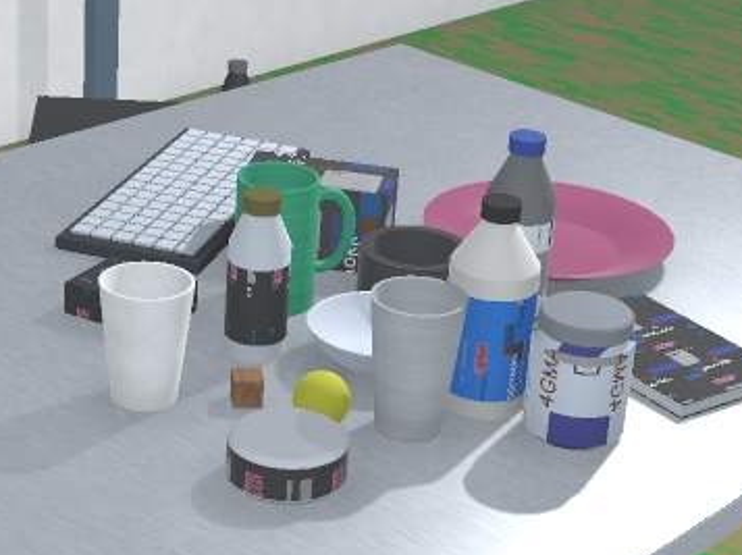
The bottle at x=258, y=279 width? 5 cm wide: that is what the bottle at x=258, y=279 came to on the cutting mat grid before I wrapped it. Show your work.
Physical size ≈ 5.0 cm (from the question)
There's nothing to calculate: the width is 5.0 cm.
